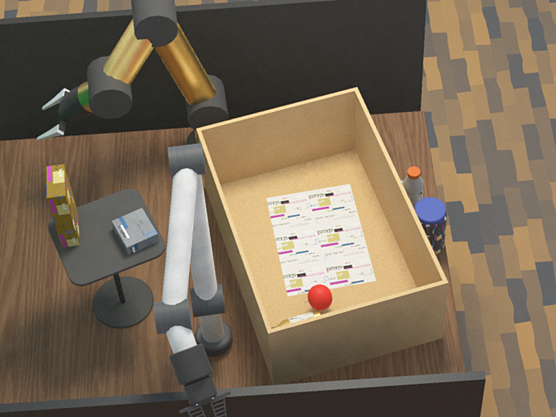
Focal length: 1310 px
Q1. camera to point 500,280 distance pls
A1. ~13.2 ft

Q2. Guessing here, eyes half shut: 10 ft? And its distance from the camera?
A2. ~13.2 ft

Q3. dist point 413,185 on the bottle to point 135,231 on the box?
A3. ~2.3 ft

